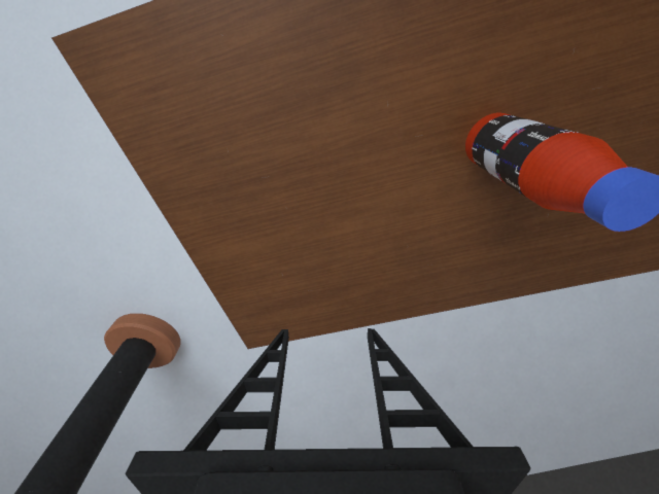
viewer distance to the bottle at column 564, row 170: 166 millimetres
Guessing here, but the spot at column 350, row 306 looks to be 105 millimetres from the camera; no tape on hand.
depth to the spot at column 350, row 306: 377 millimetres
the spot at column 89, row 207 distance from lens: 299 millimetres
